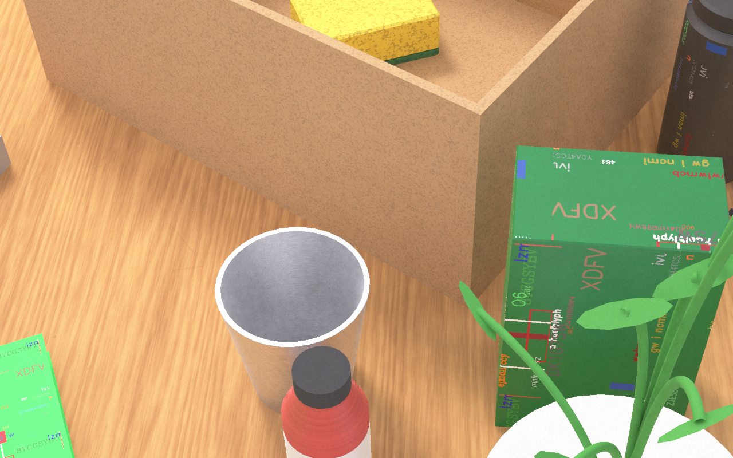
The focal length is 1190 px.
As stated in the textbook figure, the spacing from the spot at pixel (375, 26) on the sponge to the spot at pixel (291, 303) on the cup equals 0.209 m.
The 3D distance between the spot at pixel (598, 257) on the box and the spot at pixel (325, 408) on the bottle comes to 0.122 m.
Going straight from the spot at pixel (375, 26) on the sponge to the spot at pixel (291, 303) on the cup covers 0.209 m.
